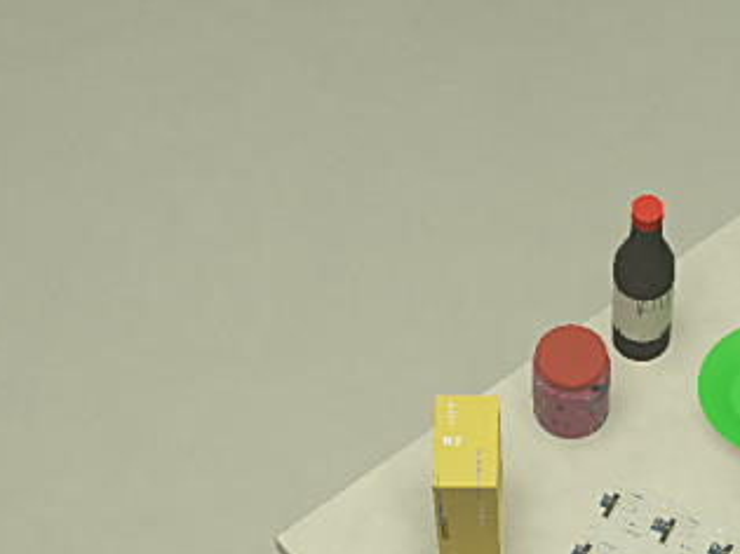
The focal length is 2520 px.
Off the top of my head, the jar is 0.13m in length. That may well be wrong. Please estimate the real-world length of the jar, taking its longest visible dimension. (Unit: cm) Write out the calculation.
Depth ≈ 244.7 cm
Edges: (570, 325), (570, 437)
Apparent size = 437 − 325 = 112 px
True size = depth × apparent size / focal length = 244.7 × 112 / 2520 = 10.9 cm
